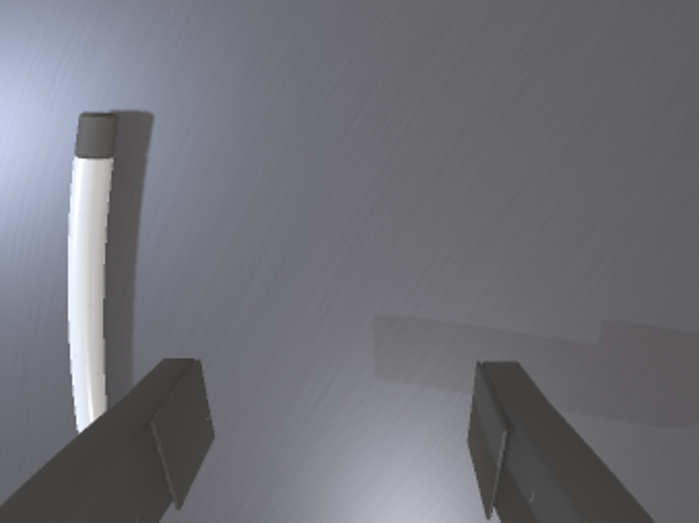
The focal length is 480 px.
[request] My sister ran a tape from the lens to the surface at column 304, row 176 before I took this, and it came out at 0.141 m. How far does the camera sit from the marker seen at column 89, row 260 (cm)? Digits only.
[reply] 13.9
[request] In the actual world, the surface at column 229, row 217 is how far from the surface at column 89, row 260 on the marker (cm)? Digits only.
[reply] 4.8
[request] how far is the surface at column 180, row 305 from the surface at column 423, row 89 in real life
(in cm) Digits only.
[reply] 10.3
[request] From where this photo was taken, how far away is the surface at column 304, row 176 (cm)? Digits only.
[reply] 14.1
